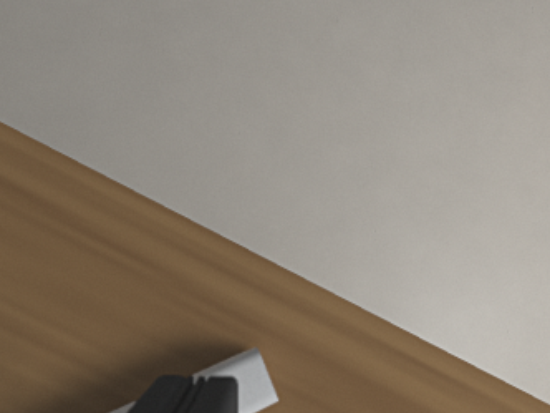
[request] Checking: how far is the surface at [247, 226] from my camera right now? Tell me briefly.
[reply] Measured from the camera, the surface at [247, 226] is 88.2 centimetres away.
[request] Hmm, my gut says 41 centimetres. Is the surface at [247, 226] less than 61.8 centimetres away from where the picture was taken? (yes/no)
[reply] No
